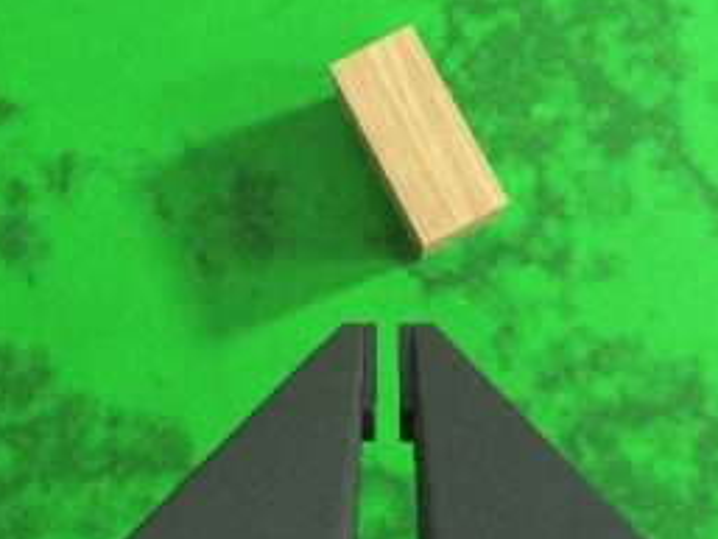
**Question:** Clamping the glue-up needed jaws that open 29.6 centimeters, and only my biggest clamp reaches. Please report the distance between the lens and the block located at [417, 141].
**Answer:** 22.7 centimeters

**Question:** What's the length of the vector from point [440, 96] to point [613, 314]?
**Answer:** 9.2 centimeters

